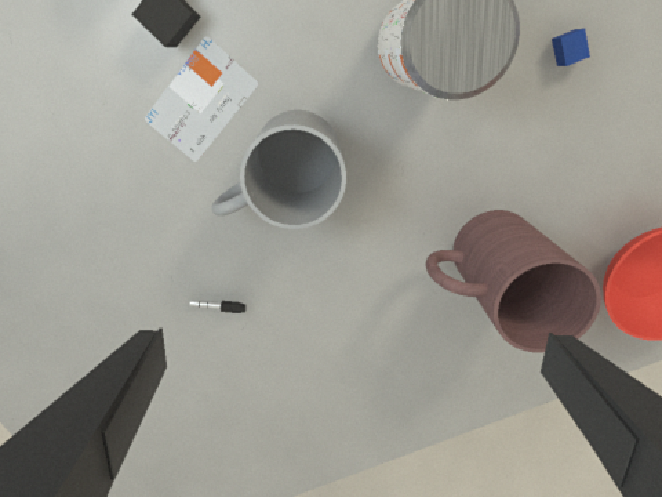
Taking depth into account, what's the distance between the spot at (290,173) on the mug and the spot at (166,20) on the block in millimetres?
148 millimetres.

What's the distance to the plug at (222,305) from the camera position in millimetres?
457 millimetres.

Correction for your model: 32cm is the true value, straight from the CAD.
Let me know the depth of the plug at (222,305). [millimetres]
320 millimetres.

